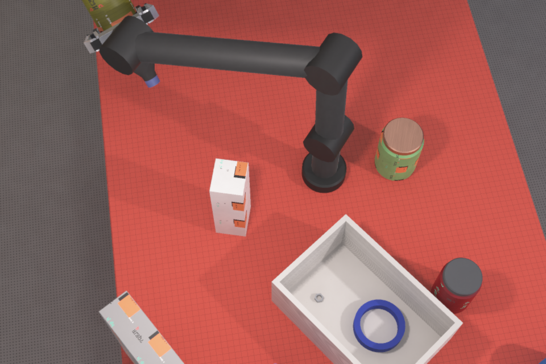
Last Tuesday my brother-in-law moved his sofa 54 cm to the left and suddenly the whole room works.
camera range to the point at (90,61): 291 cm.
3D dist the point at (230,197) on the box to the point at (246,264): 20 cm.
